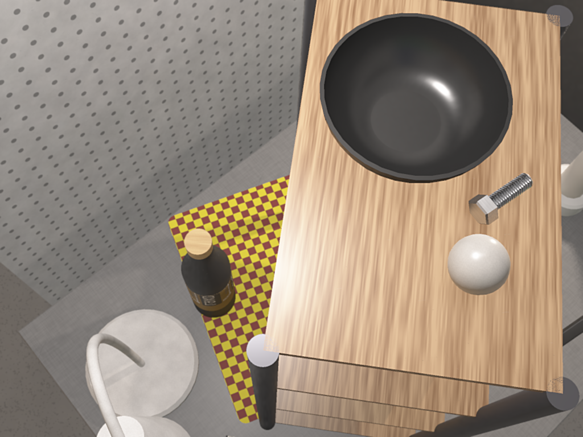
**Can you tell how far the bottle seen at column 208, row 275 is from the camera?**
Estimated at 80.3 centimetres.

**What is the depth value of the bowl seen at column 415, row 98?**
51.2 centimetres, roughly.

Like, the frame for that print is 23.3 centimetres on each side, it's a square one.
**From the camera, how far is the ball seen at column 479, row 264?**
Its depth is about 42.9 centimetres.

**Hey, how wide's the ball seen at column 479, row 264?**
Roughly 3.9 centimetres.

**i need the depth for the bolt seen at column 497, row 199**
Somewhere near 47.2 centimetres.

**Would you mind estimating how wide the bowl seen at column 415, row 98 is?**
Around 13.2 centimetres, I'd say.

